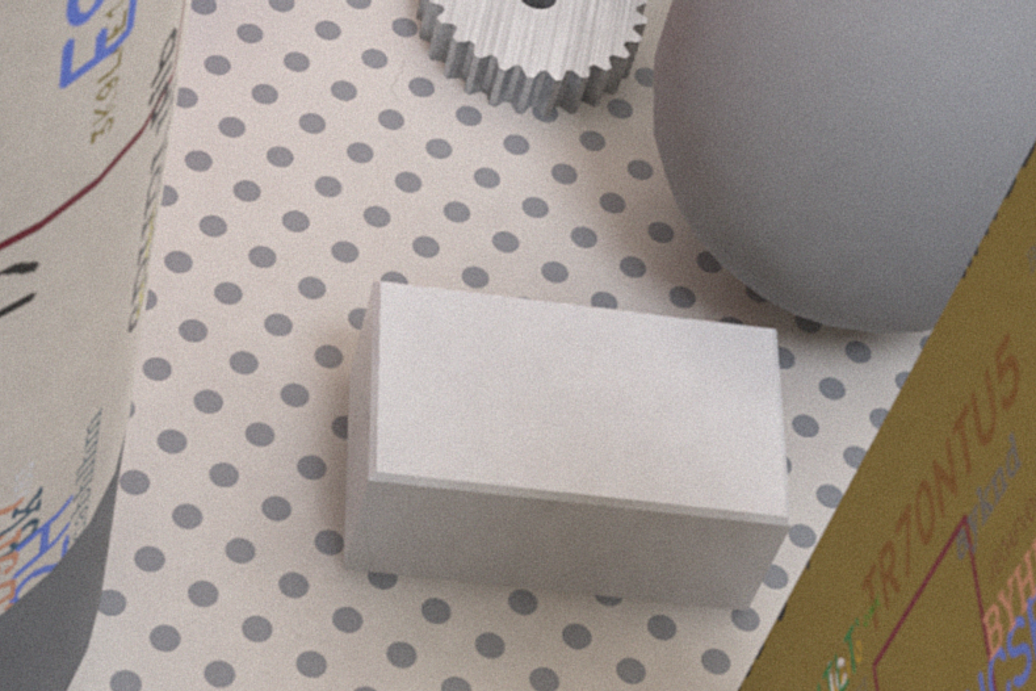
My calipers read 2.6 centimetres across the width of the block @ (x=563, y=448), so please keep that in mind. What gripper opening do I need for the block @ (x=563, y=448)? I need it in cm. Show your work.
Actual span: about 2.6 cm (from the question)
Answer: 2.6 cm
